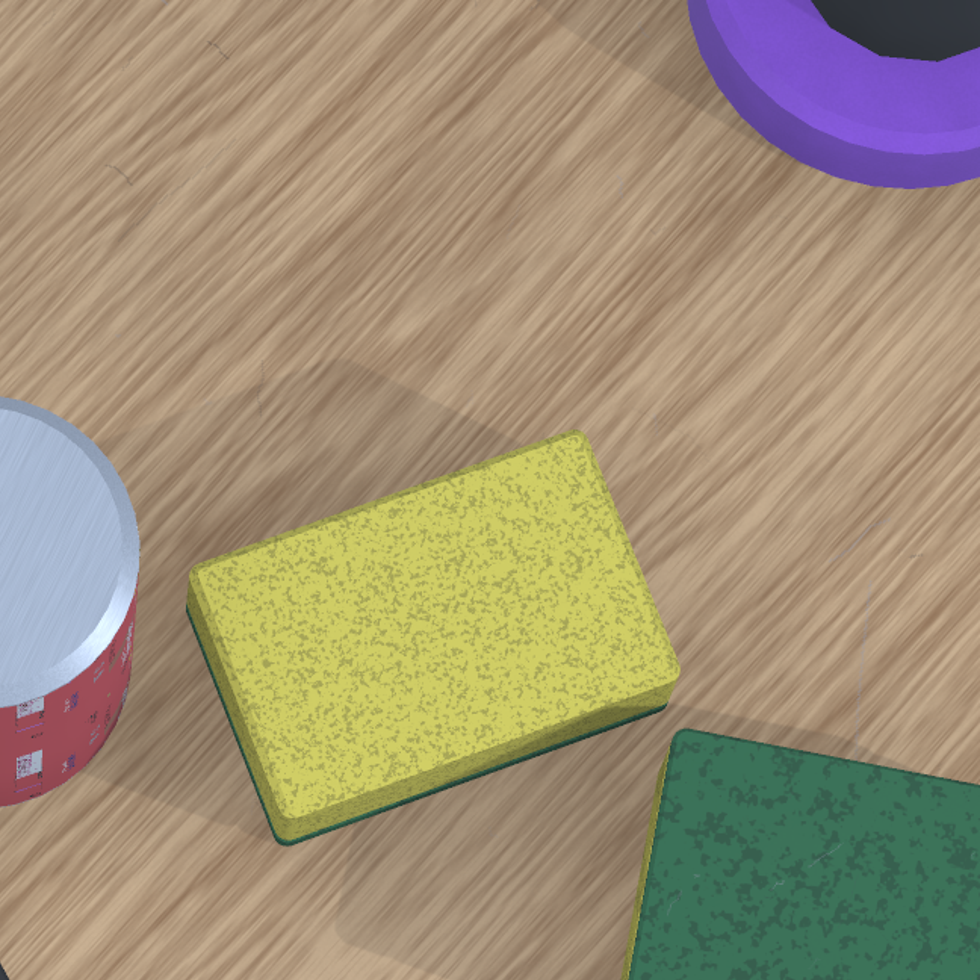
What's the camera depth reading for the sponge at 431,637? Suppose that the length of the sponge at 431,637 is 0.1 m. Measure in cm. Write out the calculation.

Physical size = 10.0 cm, as given
Endpoints: (225, 711), (637, 561)
Apparent size = √((637 - 225)² + (711 - 561)²) = 438 px
Focal length ≈ 6910 px
Distance from the camera = focal length · physical size / apparent size = 6910 · 10.0 / 438 = 157.8 cm
